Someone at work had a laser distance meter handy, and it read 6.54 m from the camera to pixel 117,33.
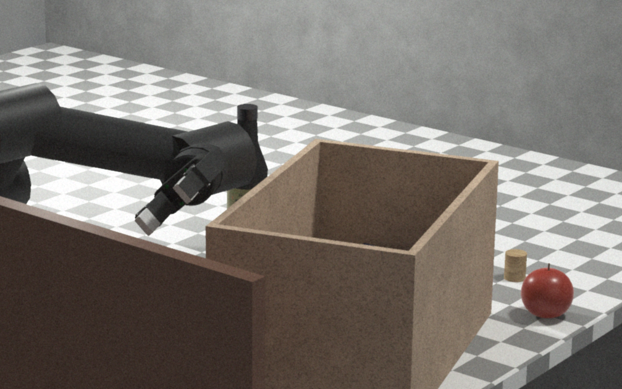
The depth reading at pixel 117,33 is 6.54 m.
